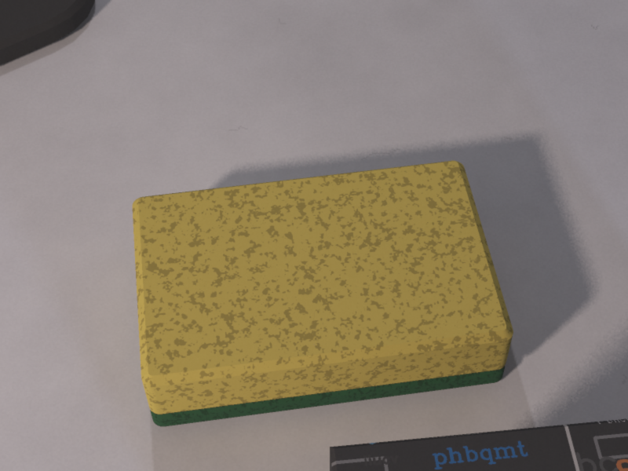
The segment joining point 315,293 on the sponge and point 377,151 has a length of 0.078 m.
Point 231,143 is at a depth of 0.354 m.
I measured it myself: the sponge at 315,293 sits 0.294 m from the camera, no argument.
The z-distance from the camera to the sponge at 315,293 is 0.294 m.
